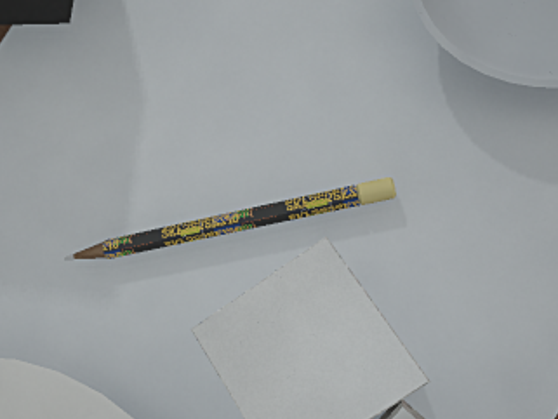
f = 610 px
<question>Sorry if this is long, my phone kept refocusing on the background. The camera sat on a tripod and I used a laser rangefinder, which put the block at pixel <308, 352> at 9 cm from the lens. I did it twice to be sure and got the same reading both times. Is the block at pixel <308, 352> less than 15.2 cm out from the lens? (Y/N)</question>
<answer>Y</answer>
